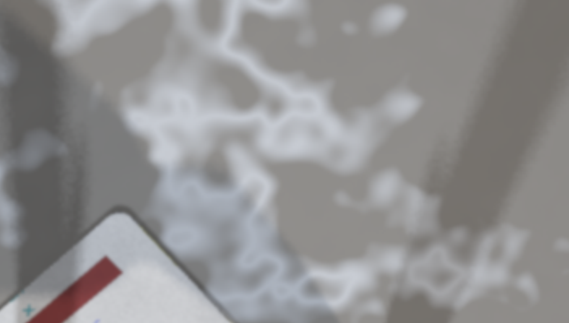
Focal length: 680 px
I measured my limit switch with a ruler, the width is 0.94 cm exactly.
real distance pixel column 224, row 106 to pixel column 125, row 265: 4 cm
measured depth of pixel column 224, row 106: 14 cm
